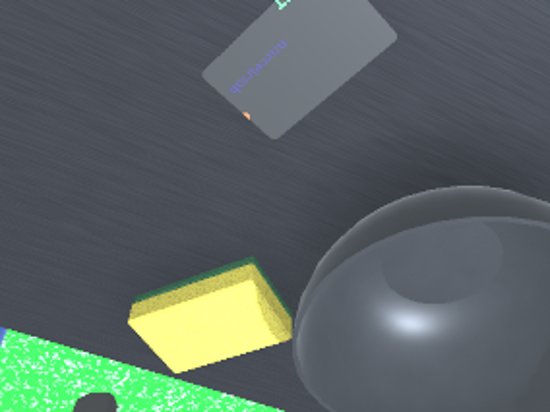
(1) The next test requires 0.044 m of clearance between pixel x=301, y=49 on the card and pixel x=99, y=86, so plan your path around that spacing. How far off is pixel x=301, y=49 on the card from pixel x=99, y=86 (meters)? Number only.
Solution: 0.106
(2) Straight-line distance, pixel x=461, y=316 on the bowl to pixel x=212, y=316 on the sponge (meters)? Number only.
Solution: 0.167
